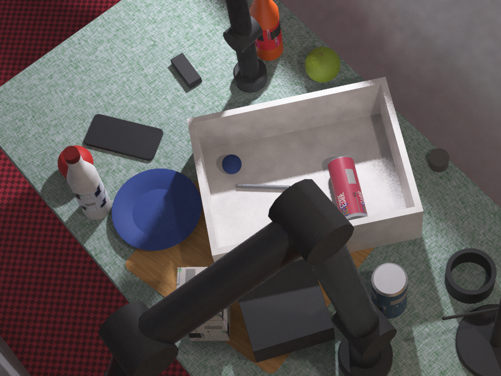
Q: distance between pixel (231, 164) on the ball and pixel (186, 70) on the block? 26 cm
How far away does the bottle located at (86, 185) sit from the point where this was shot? 223 cm
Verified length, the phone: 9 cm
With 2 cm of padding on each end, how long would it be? 13 cm
